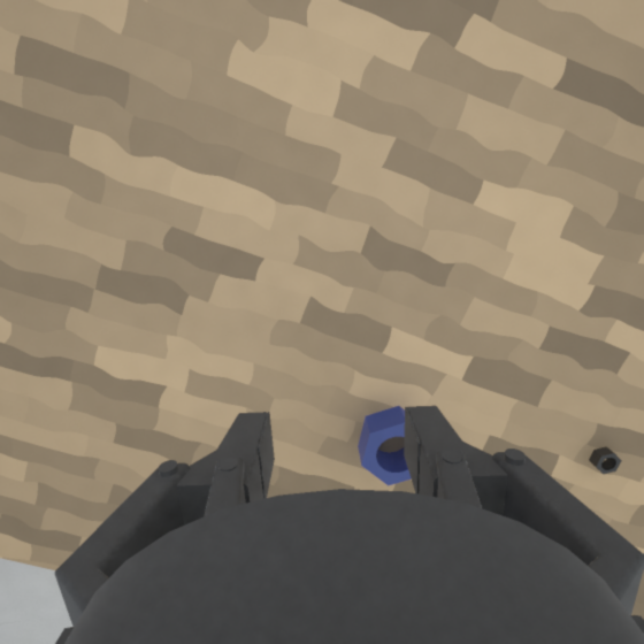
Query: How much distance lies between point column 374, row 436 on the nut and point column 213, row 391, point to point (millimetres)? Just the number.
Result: 67
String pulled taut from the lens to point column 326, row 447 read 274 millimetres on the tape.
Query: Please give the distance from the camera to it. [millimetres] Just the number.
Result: 274
